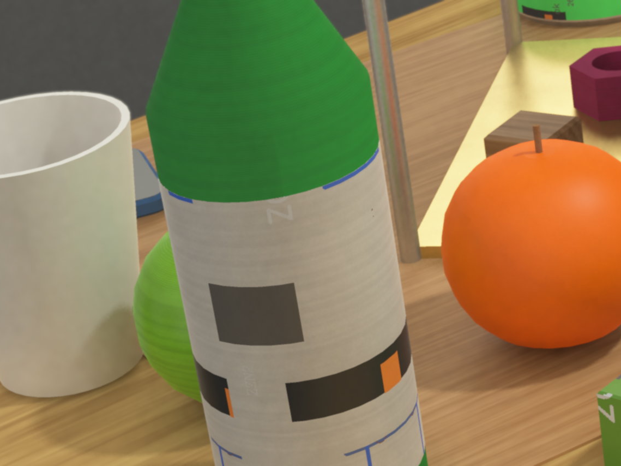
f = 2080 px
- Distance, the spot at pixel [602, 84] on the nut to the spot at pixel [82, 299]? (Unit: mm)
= 277
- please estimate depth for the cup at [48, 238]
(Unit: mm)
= 737
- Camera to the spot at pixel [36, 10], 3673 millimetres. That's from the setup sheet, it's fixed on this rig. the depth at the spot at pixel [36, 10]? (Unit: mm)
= 3673
